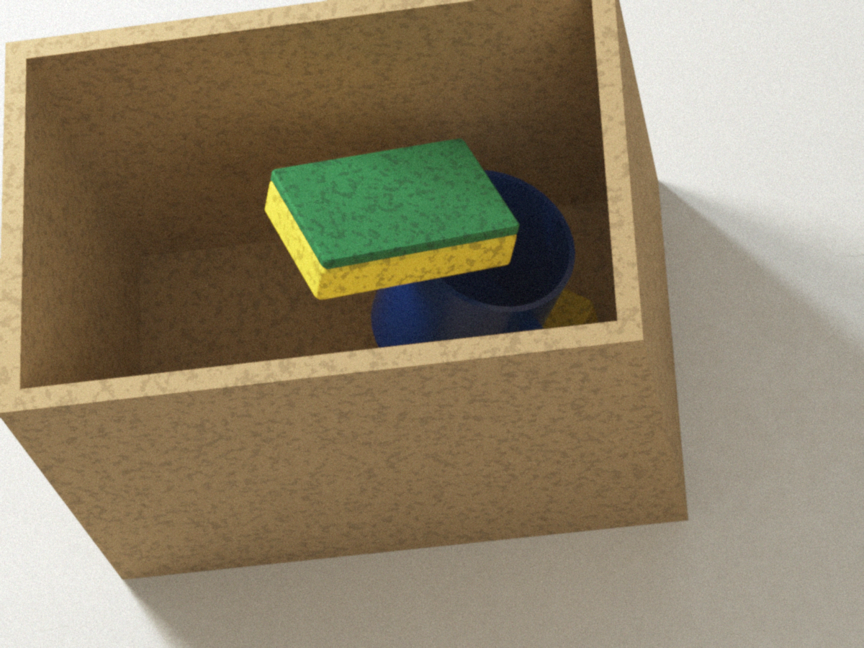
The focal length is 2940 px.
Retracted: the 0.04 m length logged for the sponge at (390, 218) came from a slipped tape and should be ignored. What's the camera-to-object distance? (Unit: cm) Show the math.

Real size: about 10.8 cm
Edges: (282, 237), (500, 196)
Apparent size = sqrt((500 - 282)^2 + (237 - 196)^2) = 222 px
Depth = focal length * real size / apparent size = 2940 * 10.8 / 222 = 143.0 cm
